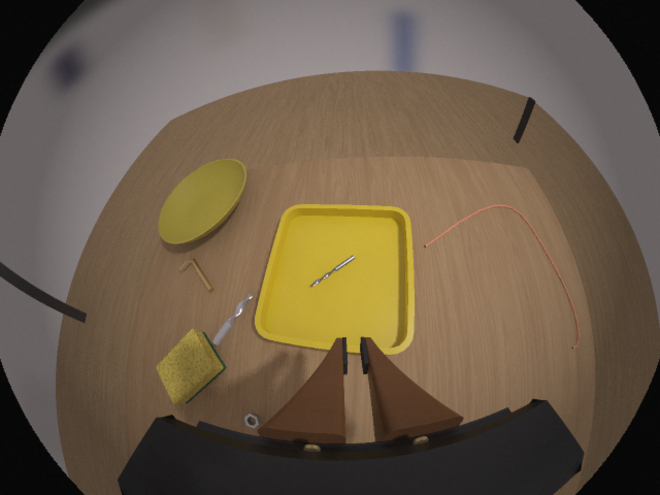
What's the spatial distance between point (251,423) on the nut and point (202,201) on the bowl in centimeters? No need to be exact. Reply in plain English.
I'd say 37 cm.
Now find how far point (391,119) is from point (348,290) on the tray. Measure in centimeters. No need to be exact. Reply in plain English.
244 cm or so.
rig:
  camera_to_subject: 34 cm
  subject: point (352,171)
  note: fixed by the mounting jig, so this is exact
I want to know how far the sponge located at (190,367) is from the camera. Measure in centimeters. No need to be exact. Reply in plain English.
It's 19 cm away.
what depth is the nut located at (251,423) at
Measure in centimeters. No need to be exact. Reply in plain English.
17 cm.
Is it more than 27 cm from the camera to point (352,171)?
Yes.
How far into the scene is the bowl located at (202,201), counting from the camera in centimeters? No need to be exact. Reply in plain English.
That's 36 cm.
